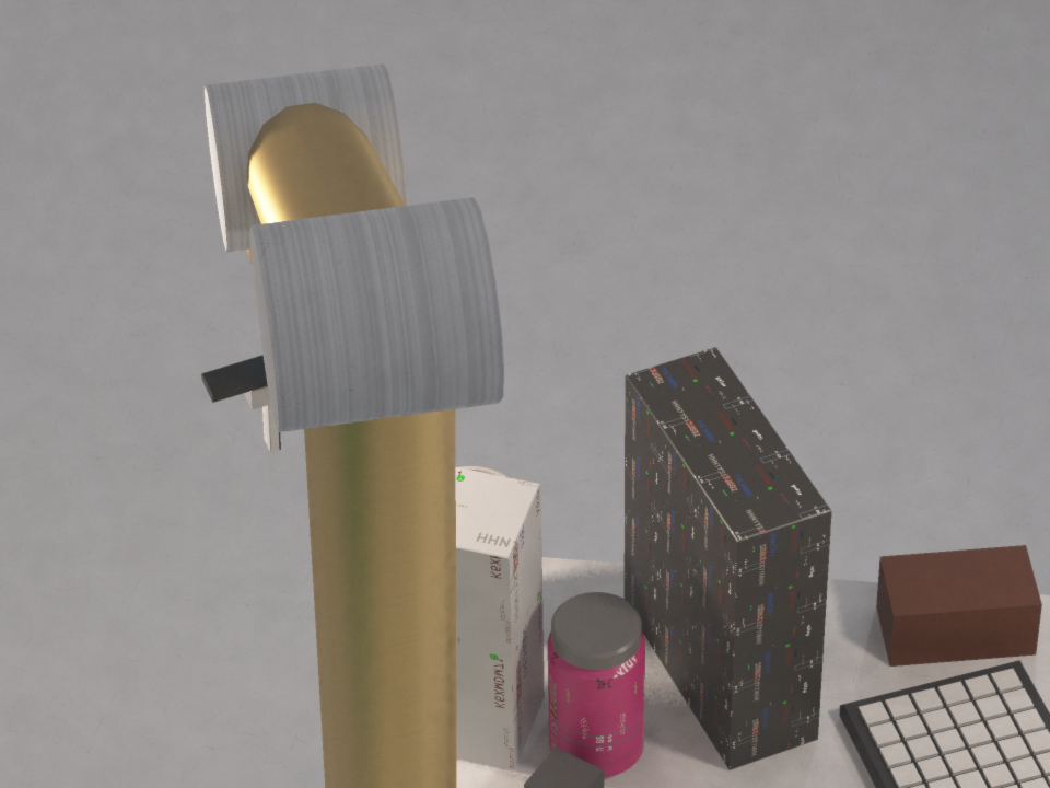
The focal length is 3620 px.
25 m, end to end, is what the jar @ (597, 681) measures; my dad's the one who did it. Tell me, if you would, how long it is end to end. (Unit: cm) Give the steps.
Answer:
25 m can't be right, so I'll go by the picture.
Distance ≈ 235.5 cm
Endpoints: (596, 592), (596, 766)
Apparent span = 766 − 592 = 174 px
True span = distance × apparent span ÷ focal length = 235.5 × 174 ÷ 3620 = 11.3 cm
